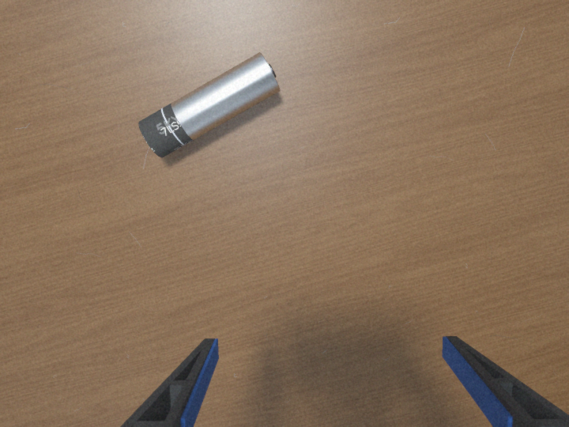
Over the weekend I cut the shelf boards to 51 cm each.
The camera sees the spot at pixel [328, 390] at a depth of 24.9 cm.
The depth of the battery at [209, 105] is 20.2 cm.
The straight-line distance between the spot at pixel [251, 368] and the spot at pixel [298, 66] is 17.2 cm.
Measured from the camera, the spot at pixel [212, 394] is 24.8 cm away.
